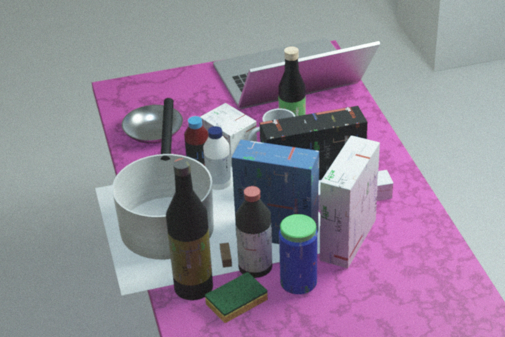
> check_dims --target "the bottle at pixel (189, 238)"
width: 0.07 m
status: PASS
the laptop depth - 2.26 m.
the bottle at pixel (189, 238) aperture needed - 0.07 m.
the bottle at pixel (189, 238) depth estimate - 1.8 m.
